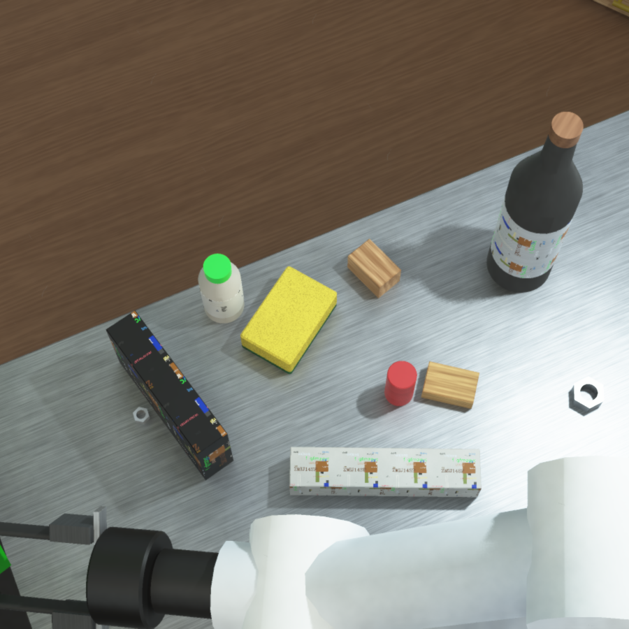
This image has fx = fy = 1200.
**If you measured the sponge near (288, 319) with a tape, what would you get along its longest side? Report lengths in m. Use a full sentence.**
The overall length of the sponge near (288, 319) works out to 0.11 meters.

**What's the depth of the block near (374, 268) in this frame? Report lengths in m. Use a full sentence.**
In camera coordinates, the block near (374, 268) has a depth of 1.37 meters.

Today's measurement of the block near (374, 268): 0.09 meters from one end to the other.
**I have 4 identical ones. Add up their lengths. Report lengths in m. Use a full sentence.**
That comes to 0.36 meters.

